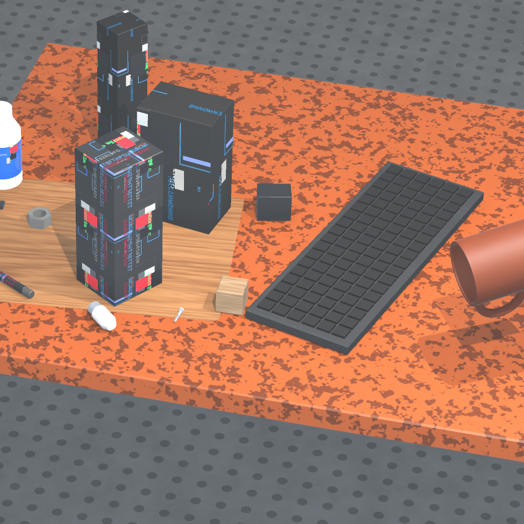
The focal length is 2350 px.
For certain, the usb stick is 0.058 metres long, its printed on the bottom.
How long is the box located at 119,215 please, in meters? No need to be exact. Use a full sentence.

The true length of the box located at 119,215, not its pixel size, is 0.2 metres.

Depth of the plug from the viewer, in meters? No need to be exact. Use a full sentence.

The camera is separated from the plug by 2.6 metres.

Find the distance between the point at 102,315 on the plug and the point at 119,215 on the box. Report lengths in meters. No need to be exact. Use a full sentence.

The segment joining the point at 102,315 on the plug and the point at 119,215 on the box has a length of 0.1 metres.

